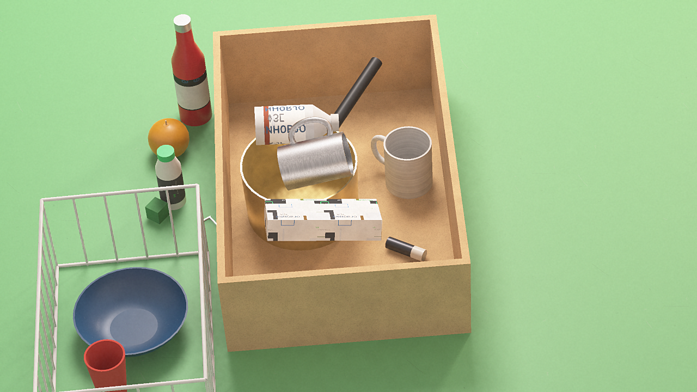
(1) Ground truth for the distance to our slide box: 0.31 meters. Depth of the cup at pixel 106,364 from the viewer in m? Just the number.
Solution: 3.16
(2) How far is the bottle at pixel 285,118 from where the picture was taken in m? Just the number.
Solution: 3.35
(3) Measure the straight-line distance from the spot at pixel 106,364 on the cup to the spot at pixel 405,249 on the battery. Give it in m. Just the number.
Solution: 0.55
